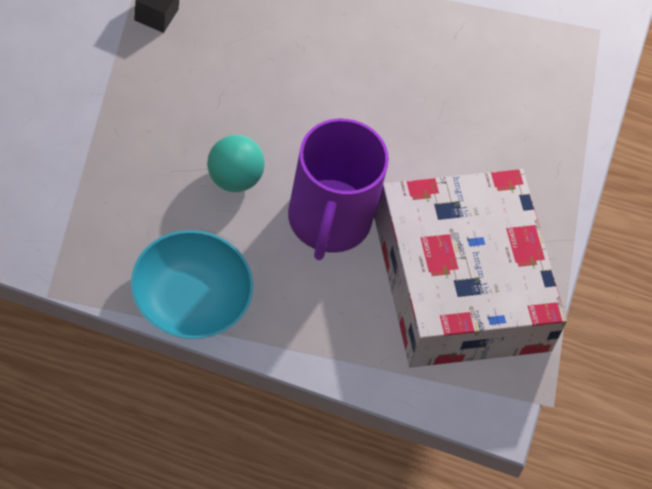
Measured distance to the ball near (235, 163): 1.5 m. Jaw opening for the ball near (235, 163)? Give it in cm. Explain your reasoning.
Depth = 150.0 cm (from the question)
Opposite edges: (210, 176), (260, 151)
Size in the image = √((260 - 210)² + (176 - 151)²) = 56 px
Focal length ≈ 1890 px
Actual size = depth × size in the image / focal length = 150.0 × 56 / 1890 = 4.4 cm
